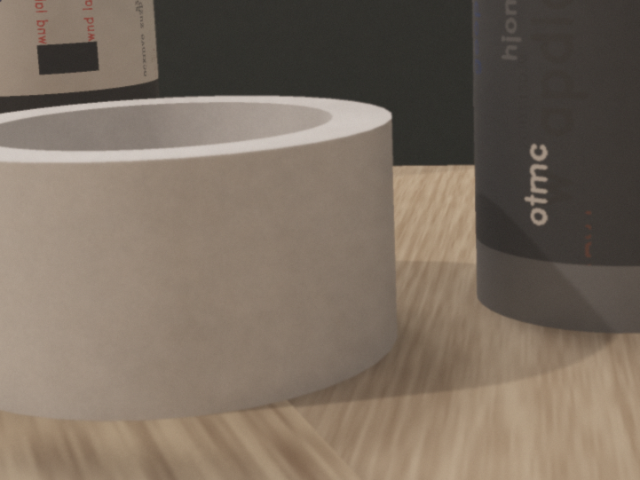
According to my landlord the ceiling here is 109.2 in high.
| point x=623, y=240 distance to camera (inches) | 10.1 |
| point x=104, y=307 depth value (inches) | 8.6 |
